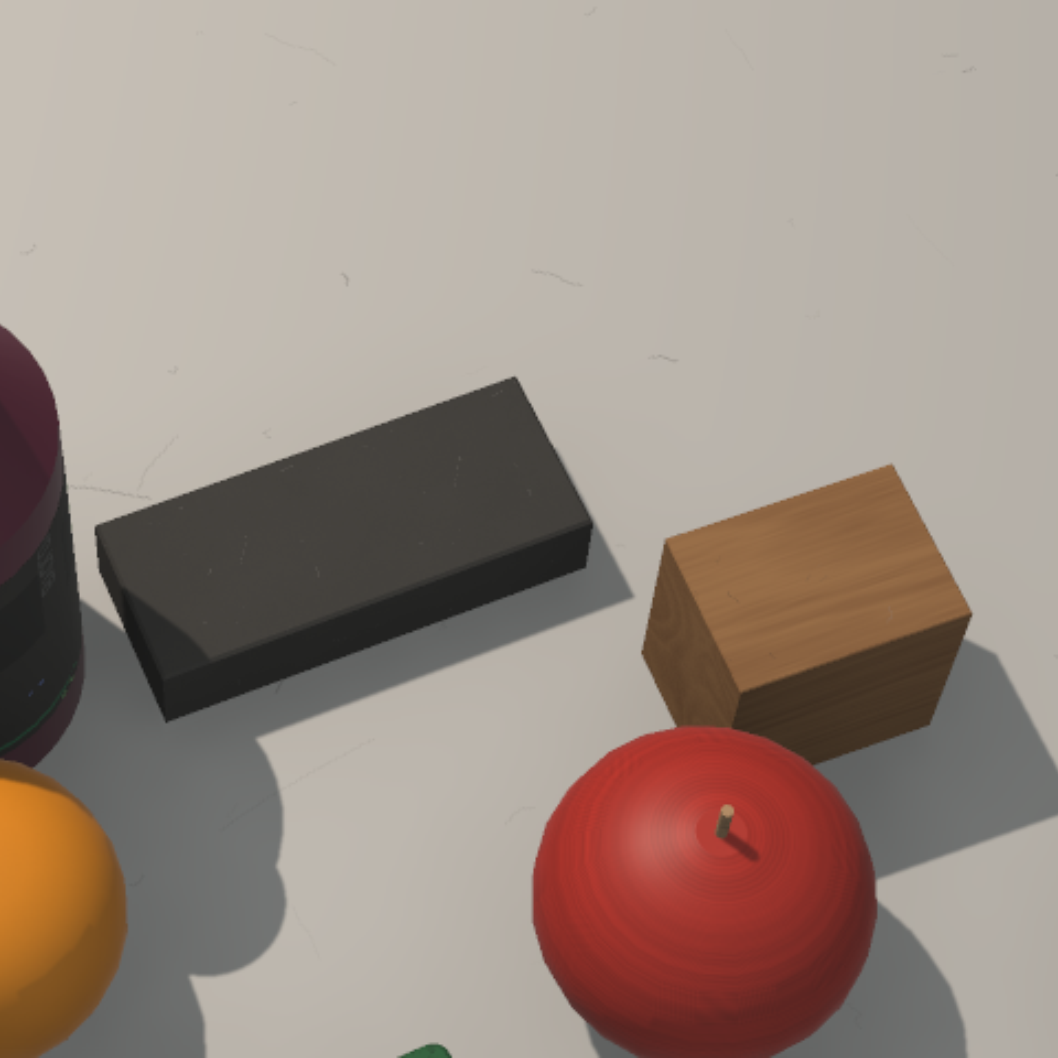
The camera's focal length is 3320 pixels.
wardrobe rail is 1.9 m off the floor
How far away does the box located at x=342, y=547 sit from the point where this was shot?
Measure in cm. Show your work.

Actual span: about 4.5 cm
Edge pixels: (310, 451), (381, 643)
Span in pixels = sqrt((381 - 310)^2 + (643 - 451)^2) = 205 px
Depth = focal length * actual span / span in pixels = 3320 * 4.5 / 205 = 72.9 cm
